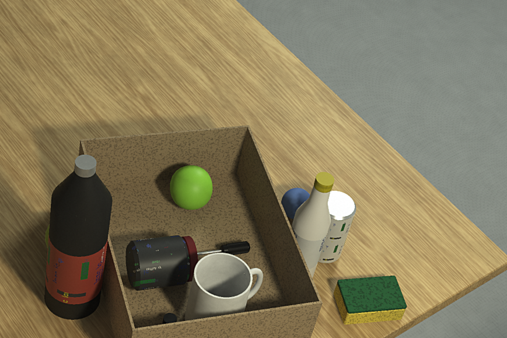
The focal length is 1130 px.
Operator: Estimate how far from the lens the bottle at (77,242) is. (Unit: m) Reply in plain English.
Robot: Approximately 1.65 m.
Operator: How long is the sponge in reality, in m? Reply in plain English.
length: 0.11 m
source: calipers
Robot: 0.11 m, going by the figure you gave.
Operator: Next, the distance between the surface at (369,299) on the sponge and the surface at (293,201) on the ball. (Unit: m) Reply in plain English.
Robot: Straight line: 0.23 m.
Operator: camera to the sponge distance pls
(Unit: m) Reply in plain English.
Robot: That's 1.83 m.
